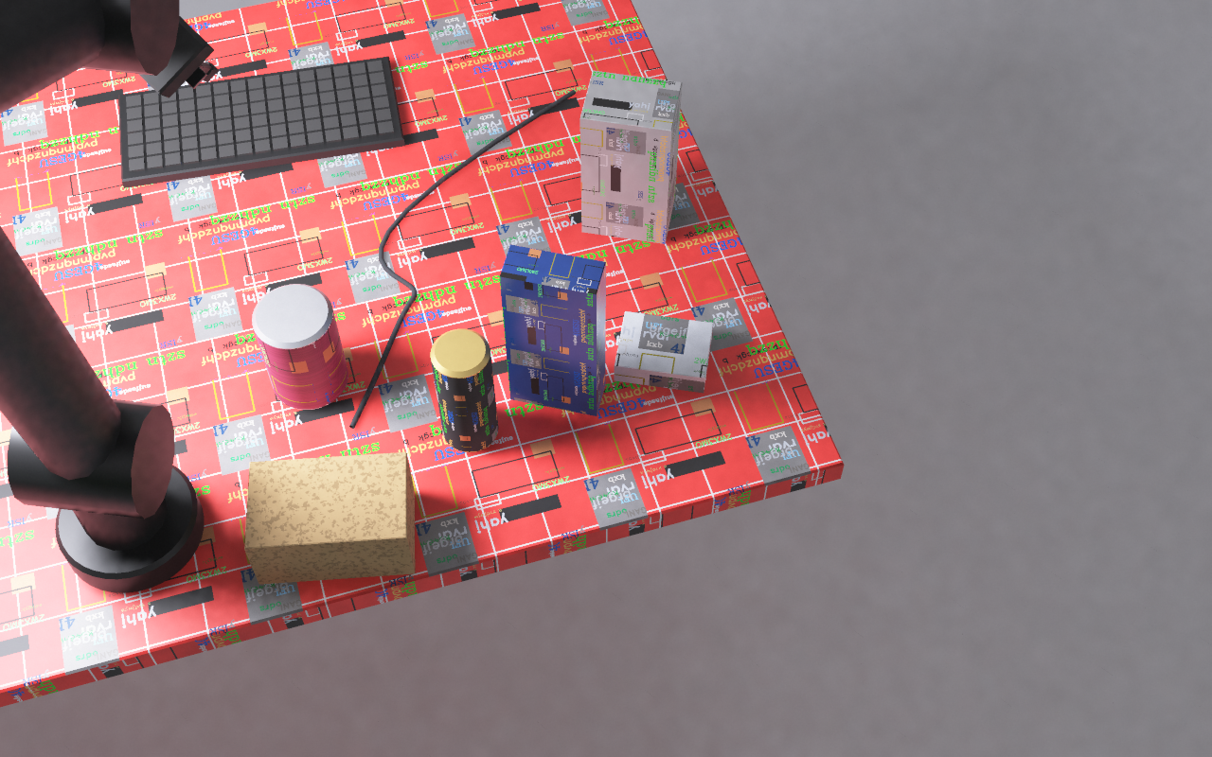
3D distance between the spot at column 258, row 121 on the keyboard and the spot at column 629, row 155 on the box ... 0.44 meters
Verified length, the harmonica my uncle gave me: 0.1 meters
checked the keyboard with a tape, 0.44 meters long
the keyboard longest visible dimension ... 0.44 meters
